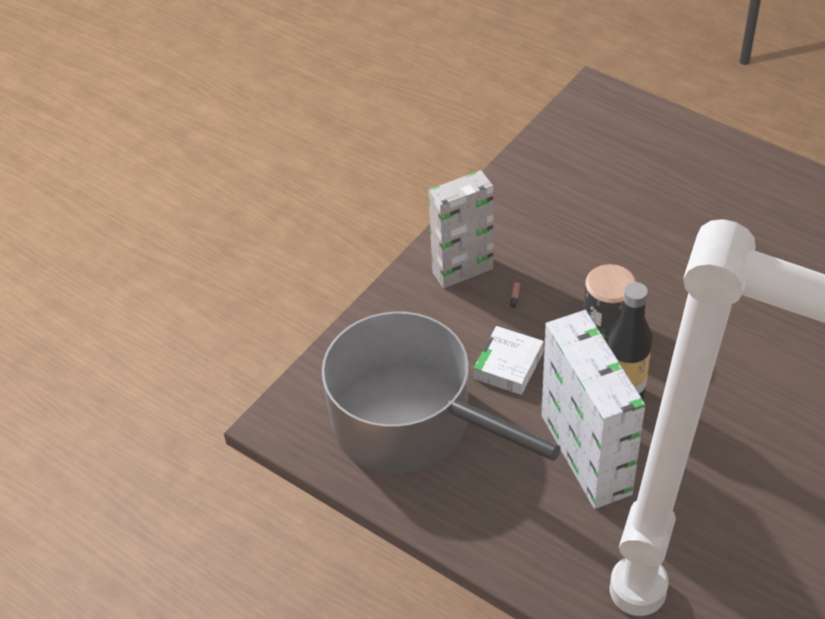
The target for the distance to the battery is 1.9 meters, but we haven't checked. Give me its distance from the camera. about 2.07 meters
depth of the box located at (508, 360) about 1.97 meters
